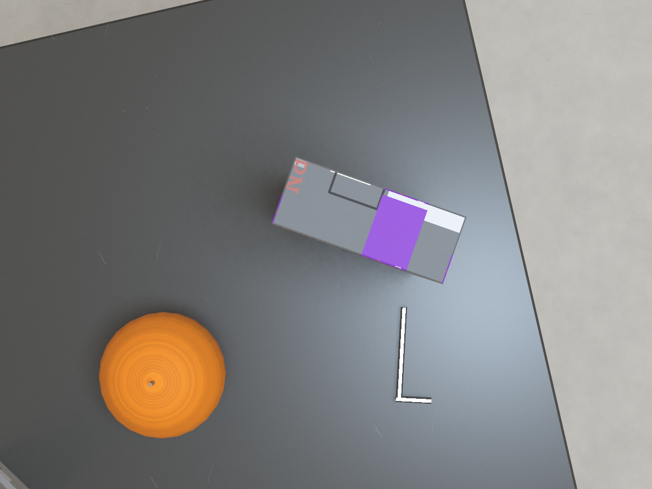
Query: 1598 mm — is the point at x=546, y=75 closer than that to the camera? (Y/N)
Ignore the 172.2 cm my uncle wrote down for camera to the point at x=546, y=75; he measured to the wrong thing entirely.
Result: Y
